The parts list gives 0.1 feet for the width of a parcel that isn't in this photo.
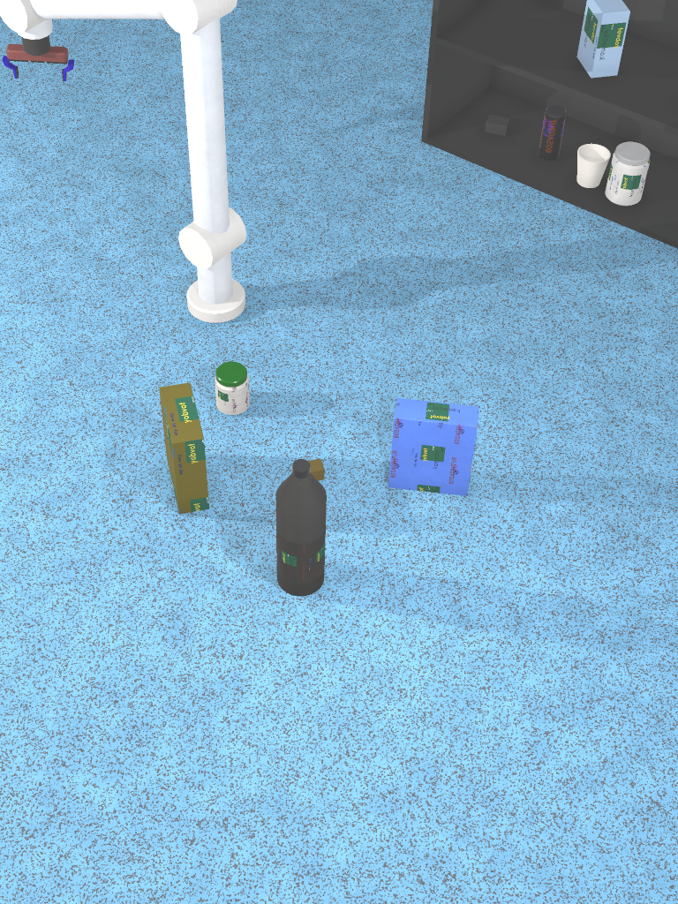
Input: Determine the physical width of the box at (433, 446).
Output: Close to 0.5 feet.
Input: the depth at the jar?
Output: The jar sits about 8.6 feet away.
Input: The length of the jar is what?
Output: Somewhere around 0.4 feet.
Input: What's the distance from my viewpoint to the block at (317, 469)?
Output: 8.4 feet.
